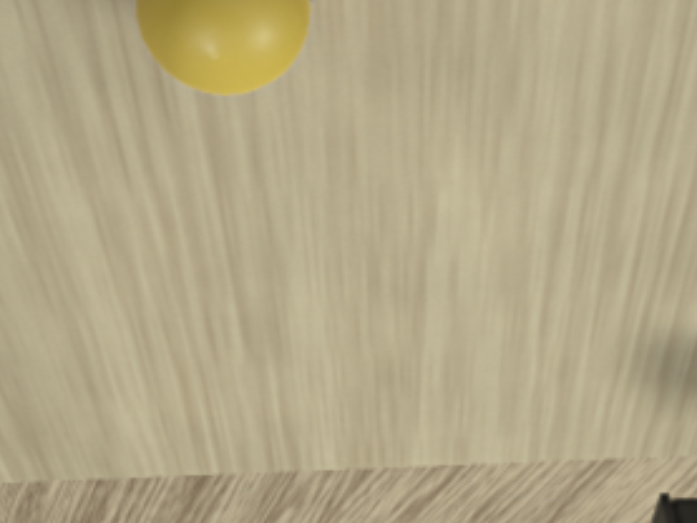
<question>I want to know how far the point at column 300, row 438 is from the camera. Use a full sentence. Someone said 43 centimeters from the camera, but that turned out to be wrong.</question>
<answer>The point at column 300, row 438 sits 37.5 centimeters from the camera.</answer>
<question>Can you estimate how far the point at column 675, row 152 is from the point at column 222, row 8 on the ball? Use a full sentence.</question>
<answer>Taking depth into account, the point at column 222, row 8 on the ball and the point at column 675, row 152 are 14.5 centimeters apart.</answer>
